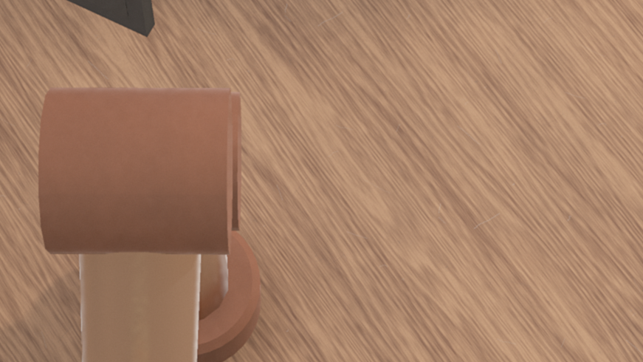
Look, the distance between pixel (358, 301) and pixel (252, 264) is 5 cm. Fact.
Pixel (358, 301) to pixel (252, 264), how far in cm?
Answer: From what you told me, 5 cm.
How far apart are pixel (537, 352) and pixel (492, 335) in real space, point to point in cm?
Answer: I get 1.9 cm.
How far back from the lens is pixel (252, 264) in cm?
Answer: That's 65 cm.
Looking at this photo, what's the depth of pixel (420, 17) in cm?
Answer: It's 72.3 cm away.
